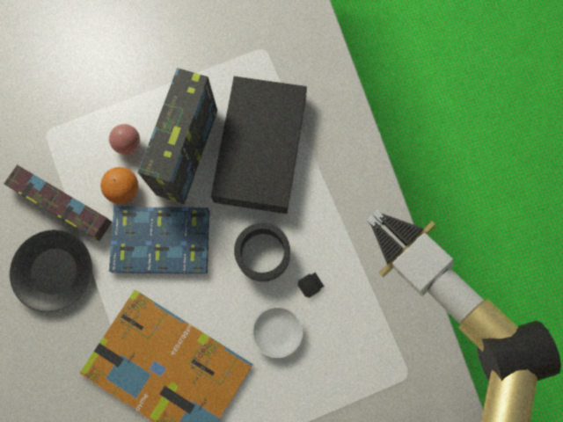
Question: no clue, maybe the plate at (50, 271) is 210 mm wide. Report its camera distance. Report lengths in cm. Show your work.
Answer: Actual size ≈ 14.4 cm
Opposite edges: (20, 301), (80, 241)
Apparent size = √((80 − 20)² + (301 − 241)²) = 85 px
Focal length ≈ 650 px
Depth = focal length × actual size ÷ apparent size = 650 × 14.4 ÷ 85 = 110.1 cm
